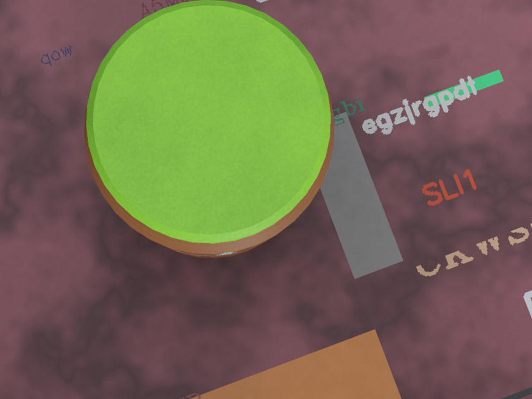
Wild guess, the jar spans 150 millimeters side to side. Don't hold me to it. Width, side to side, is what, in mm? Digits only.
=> 70
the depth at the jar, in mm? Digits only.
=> 293
